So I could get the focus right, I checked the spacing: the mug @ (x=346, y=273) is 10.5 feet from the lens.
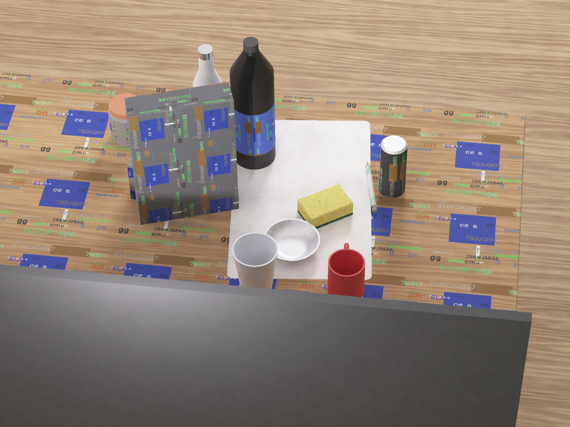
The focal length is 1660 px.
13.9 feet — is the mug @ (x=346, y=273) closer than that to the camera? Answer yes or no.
Yes.
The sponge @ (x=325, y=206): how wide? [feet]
0.2 feet.
